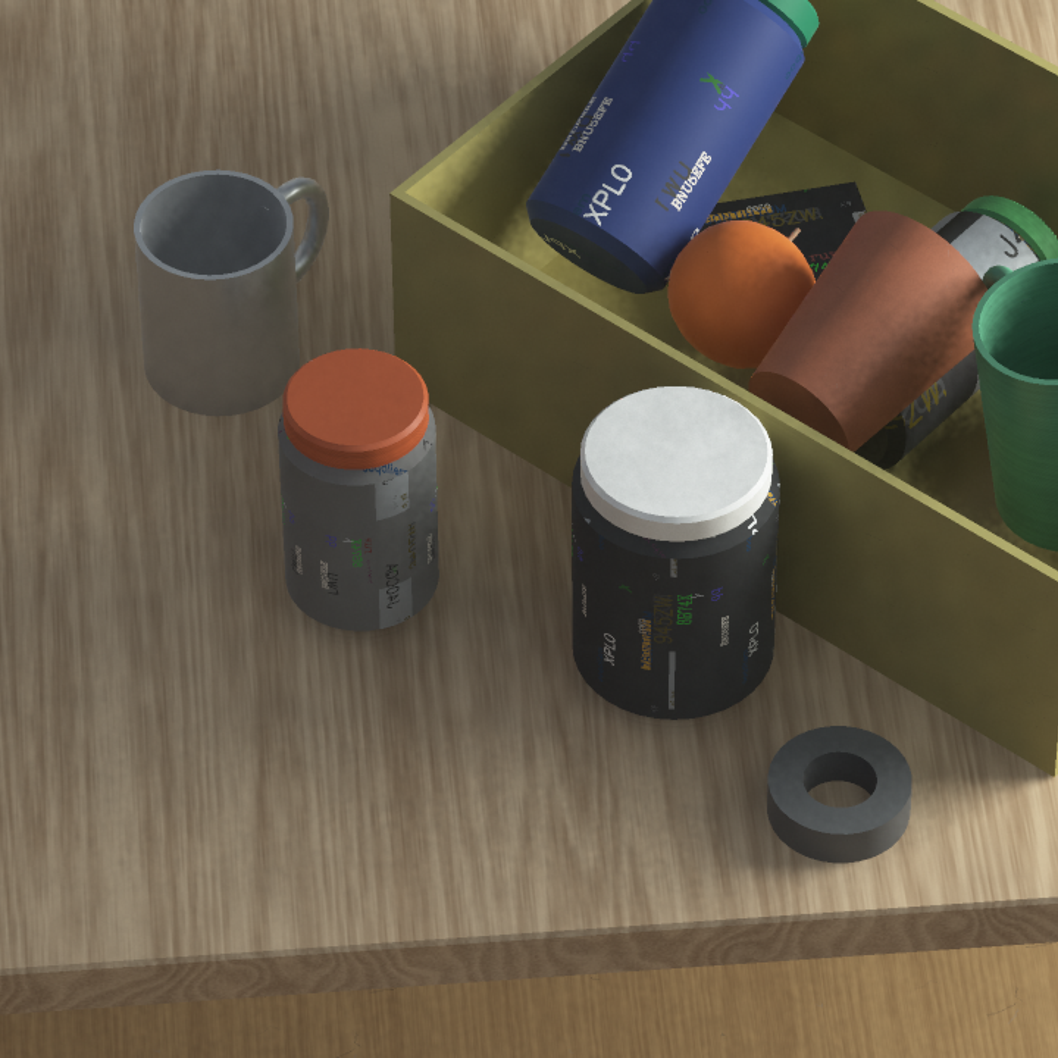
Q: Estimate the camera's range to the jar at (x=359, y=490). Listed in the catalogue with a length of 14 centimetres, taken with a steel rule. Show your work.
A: Physical size ≈ 14.0 cm (your figure)
Endpoints: (354, 348), (361, 629)
Size in pixels = √((361 - 354)² + (629 - 348)²) = 281 px
Focal length ≈ 5950 px
Distance = focal length · physical size / size in pixels = 5950 · 14.0 / 281 = 296.4 cm
